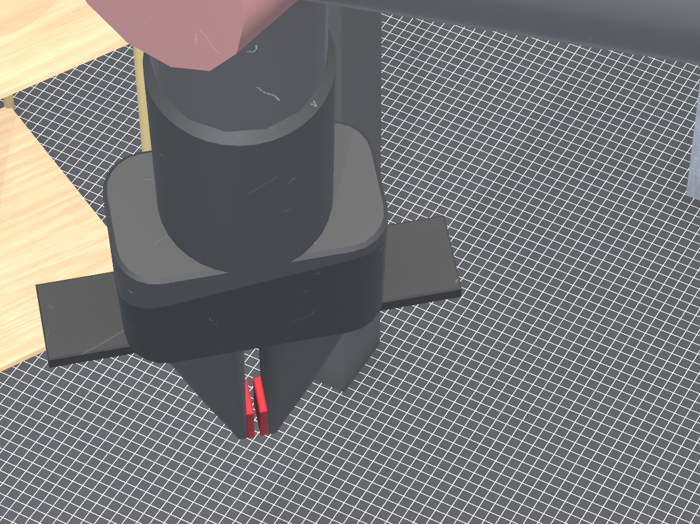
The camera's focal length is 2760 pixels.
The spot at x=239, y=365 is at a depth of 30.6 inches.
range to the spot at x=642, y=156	98.2 inches
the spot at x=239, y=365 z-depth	30.6 inches
